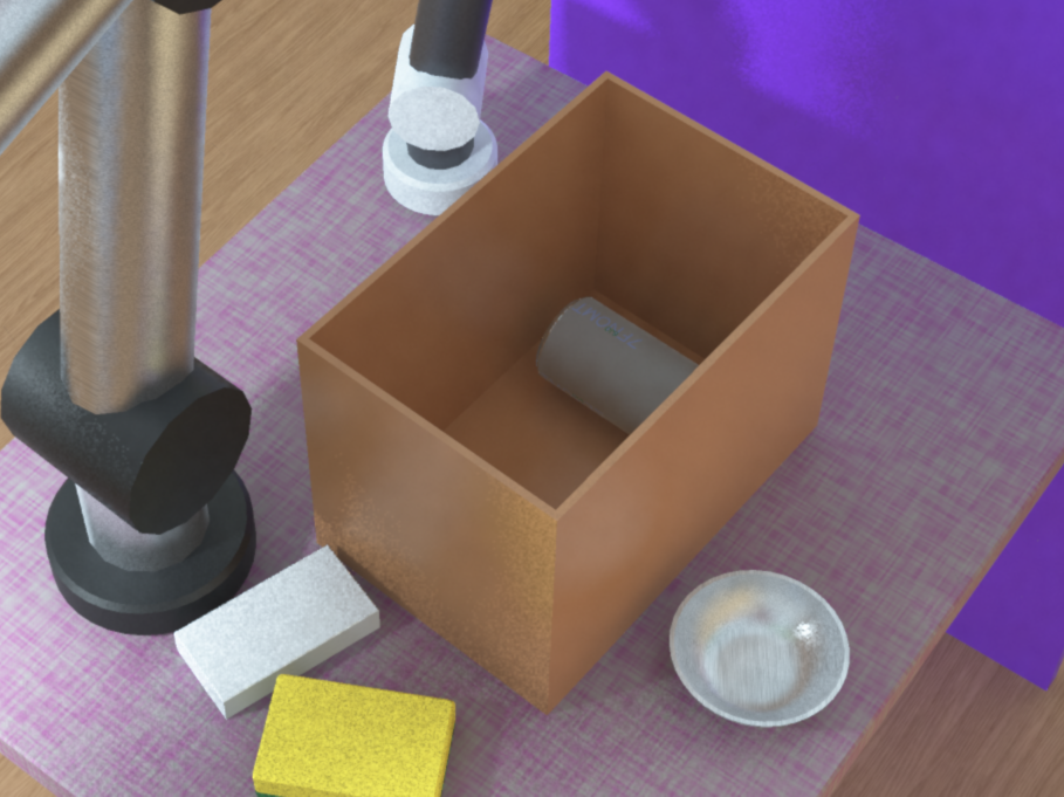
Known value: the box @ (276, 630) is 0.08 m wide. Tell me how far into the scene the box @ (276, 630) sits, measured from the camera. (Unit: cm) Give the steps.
Physical size: about 8.0 cm (given)
Edges: (253, 588), (303, 672)
Size in pixels = sqrt((303 - 253)^2 + (672 - 588)^2) = 98 px
Focal length: about 2150 px
Distance = focal length * physical size / size in pixels = 2150 * 8.0 / 98 = 175.5 cm
